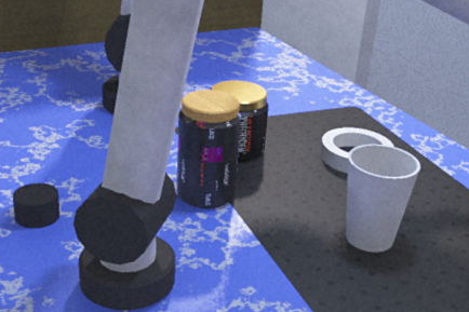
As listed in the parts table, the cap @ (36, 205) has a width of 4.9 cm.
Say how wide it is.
4.9 cm.
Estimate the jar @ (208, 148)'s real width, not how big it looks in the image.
7.4 cm.
